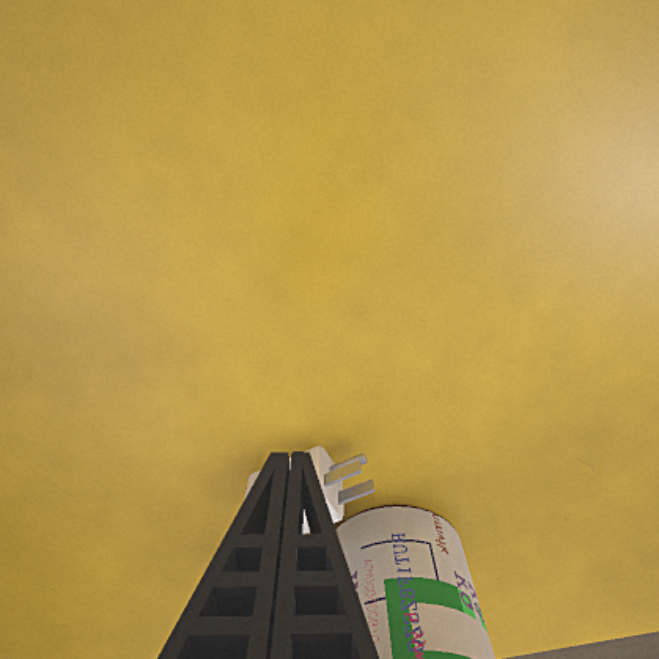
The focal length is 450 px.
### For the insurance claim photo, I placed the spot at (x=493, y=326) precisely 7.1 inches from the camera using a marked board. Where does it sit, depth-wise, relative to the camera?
7.1 inches

